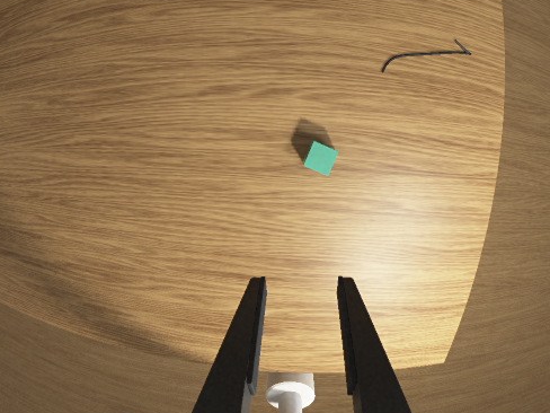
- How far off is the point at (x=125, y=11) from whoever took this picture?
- 33.5 centimeters
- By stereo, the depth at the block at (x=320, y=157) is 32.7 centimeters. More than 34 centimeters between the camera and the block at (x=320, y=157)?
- no
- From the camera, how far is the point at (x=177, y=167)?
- 37.1 centimeters
